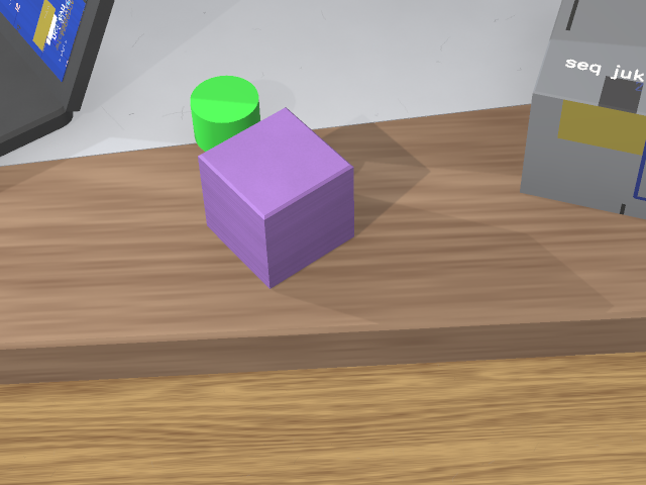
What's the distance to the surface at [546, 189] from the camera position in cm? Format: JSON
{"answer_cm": 61.4}

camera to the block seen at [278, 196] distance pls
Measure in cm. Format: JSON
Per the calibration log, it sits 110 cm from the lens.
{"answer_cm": 110}

